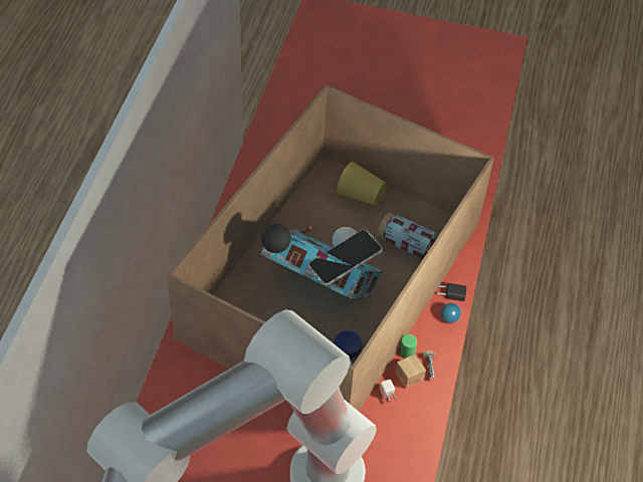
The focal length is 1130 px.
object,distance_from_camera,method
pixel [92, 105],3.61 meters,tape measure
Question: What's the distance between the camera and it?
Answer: 3.61 meters

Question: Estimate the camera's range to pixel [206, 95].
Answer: about 2.95 meters

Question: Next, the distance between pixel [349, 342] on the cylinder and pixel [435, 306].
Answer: about 0.22 meters

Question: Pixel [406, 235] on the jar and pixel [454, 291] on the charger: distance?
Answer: about 0.16 meters

